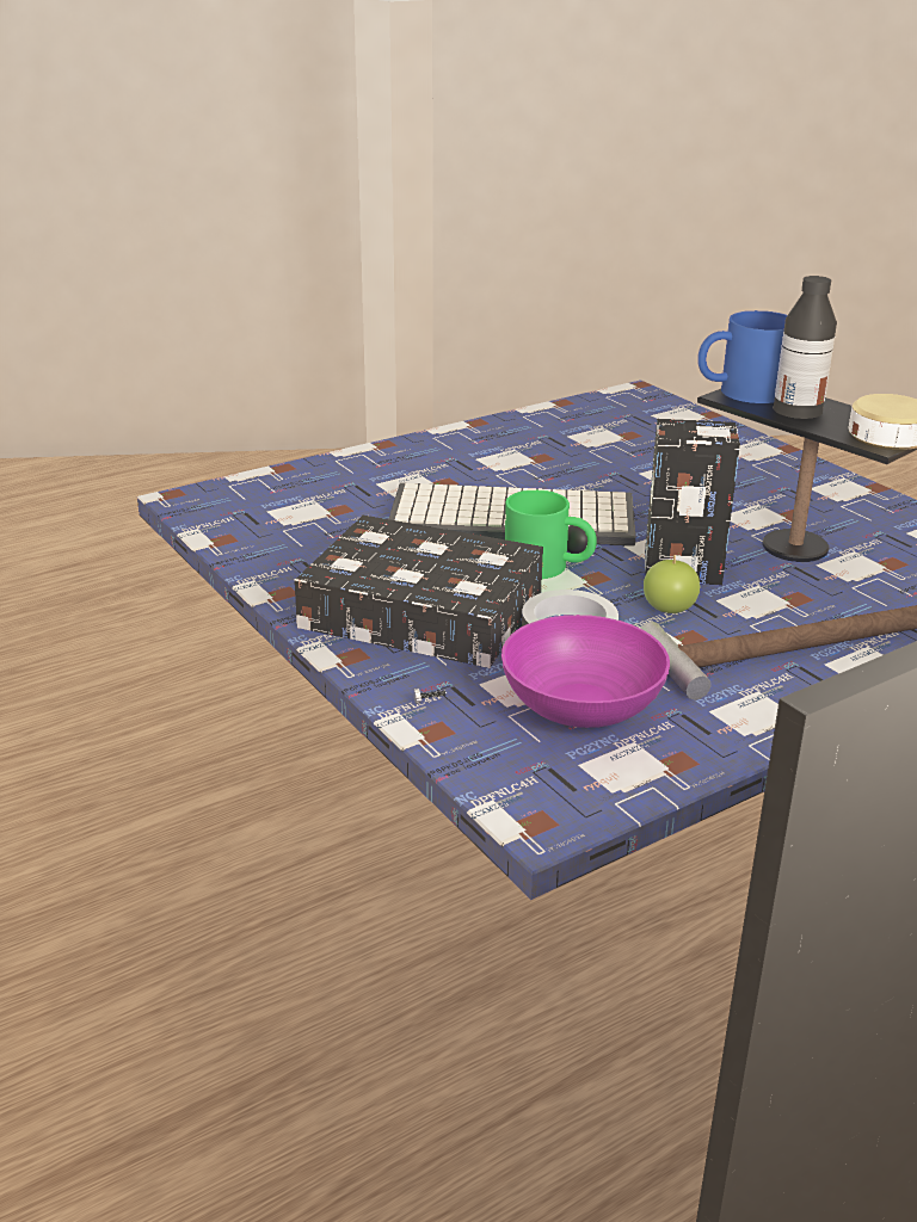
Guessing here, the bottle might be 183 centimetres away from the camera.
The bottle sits 139 centimetres from the camera.
